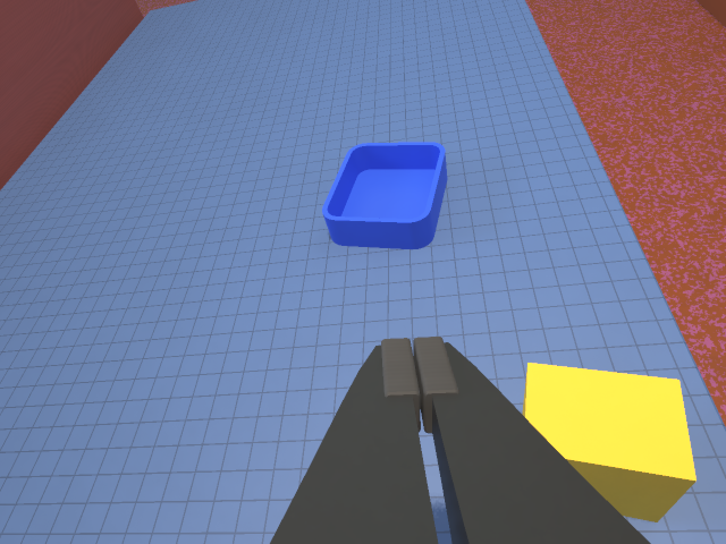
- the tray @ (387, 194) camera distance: 0.435 m
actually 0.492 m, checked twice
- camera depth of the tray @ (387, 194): 0.492 m
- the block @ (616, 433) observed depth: 0.235 m
